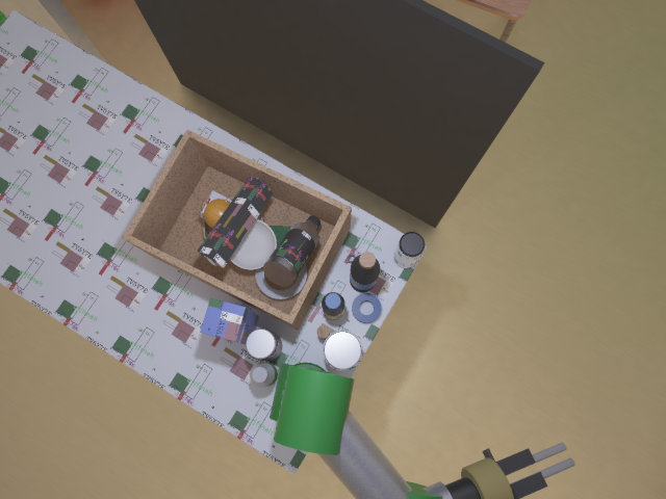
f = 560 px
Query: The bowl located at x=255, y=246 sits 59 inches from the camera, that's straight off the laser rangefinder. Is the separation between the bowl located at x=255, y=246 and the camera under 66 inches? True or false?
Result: true
